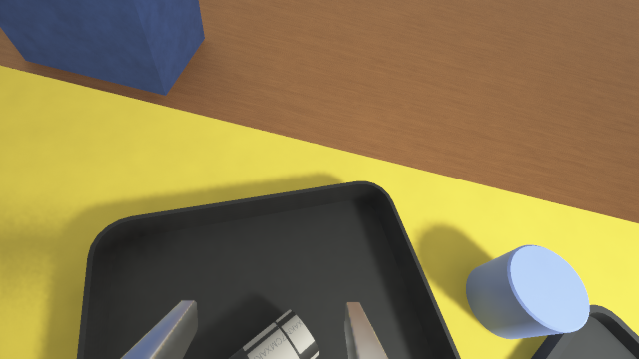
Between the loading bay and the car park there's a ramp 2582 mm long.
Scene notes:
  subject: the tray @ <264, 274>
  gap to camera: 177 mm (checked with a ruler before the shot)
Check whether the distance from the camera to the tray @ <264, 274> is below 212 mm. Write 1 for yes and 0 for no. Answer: 1
